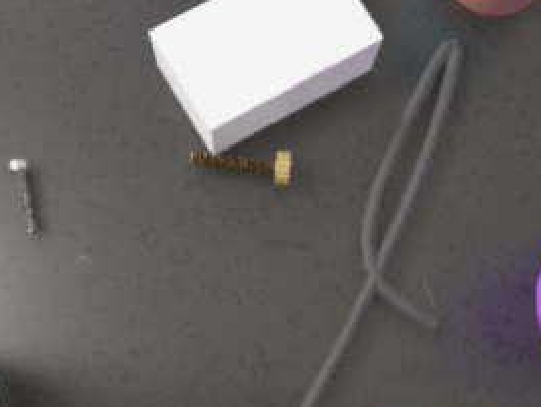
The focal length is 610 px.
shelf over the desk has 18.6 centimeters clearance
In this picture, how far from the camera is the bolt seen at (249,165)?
26.6 centimeters
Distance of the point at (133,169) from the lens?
27.2 centimeters
